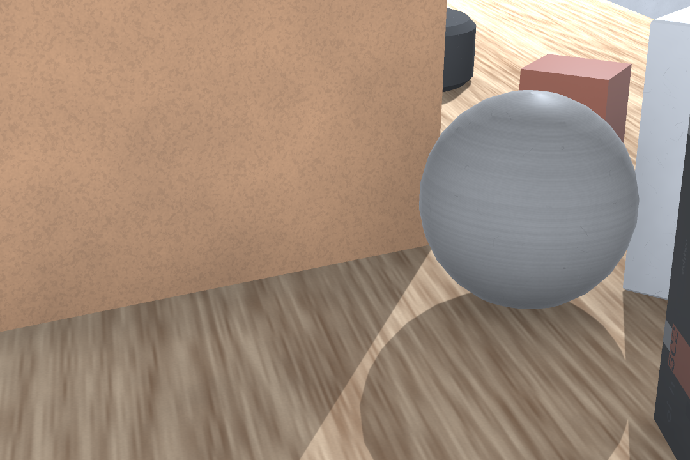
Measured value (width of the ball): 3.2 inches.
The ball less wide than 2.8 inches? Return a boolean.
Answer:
false
